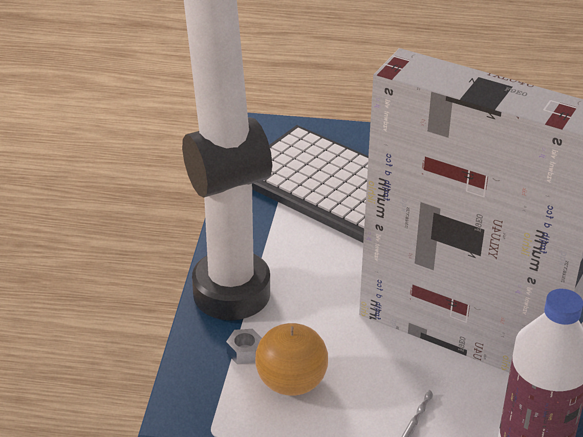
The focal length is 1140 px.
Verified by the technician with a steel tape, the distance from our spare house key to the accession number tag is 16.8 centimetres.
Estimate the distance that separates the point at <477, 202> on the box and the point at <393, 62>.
approx 14.8 centimetres
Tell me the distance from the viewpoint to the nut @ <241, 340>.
115.3 centimetres from the camera.
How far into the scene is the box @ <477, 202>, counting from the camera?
Looks like 103.1 centimetres.
